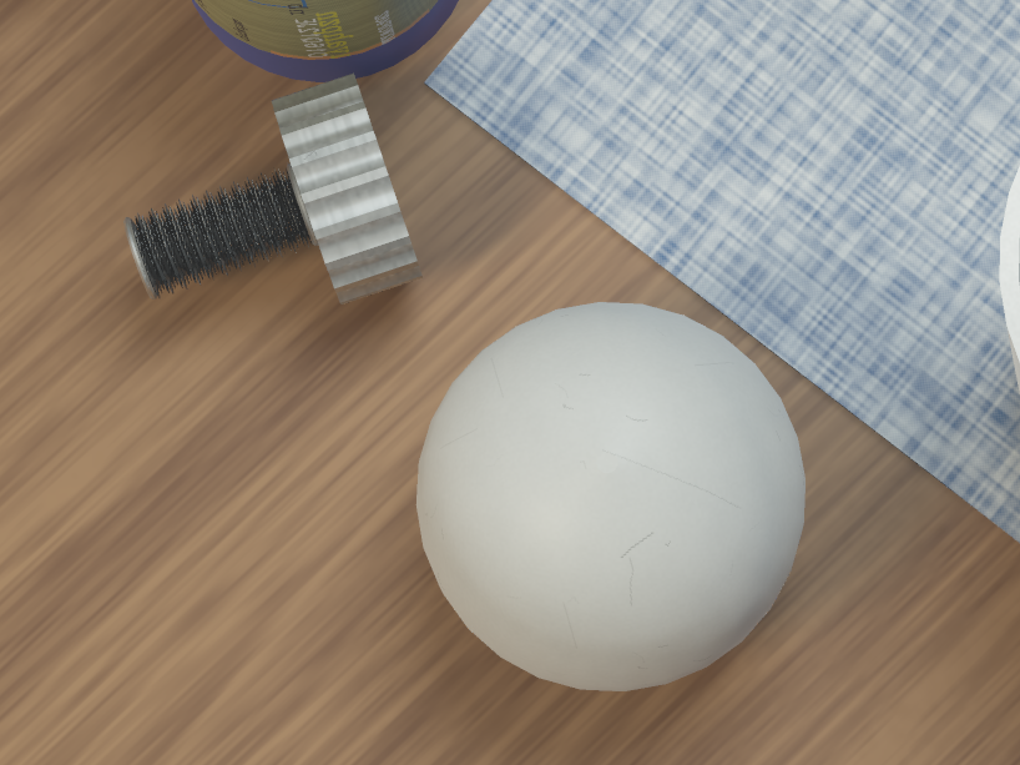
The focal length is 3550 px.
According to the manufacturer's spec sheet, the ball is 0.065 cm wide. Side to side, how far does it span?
About 0.065 meters, going by the photo. Is 0.065 cm a typo?
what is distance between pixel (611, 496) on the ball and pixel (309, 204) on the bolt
0.082 meters
